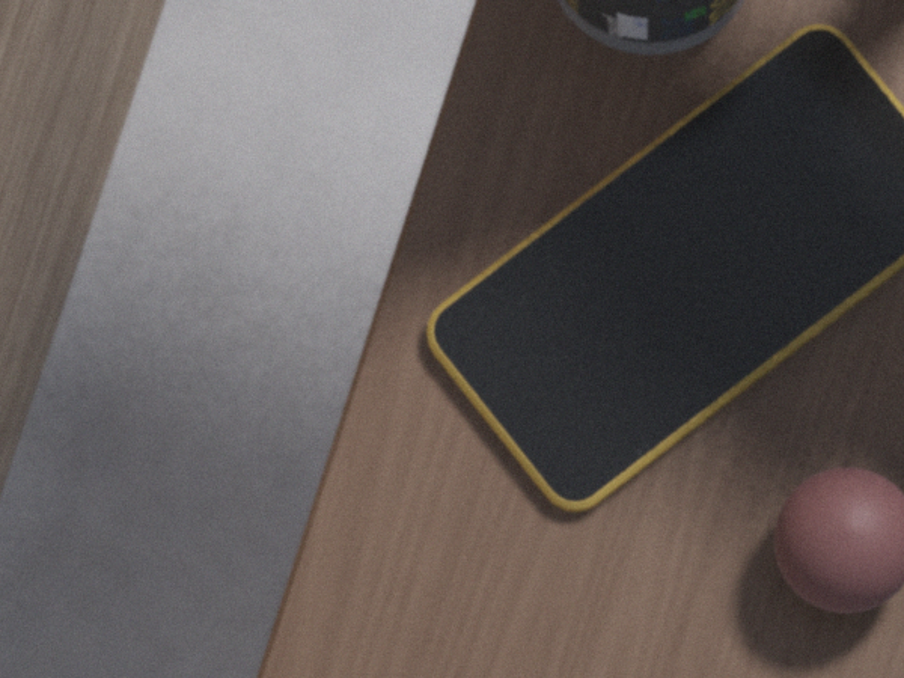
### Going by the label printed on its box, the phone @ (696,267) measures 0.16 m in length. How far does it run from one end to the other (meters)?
0.16

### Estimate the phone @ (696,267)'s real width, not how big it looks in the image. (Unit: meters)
0.08

